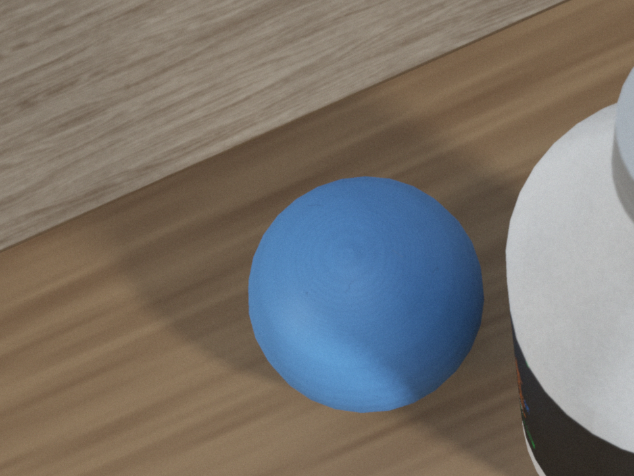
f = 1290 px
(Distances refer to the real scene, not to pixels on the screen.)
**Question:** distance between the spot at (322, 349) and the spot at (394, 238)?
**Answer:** 29 mm

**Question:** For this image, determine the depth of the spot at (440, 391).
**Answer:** 328 mm

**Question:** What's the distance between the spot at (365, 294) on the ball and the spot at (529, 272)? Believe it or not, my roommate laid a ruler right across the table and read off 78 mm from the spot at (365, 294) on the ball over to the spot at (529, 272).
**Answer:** 78 mm

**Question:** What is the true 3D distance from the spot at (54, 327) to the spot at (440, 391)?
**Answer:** 107 mm

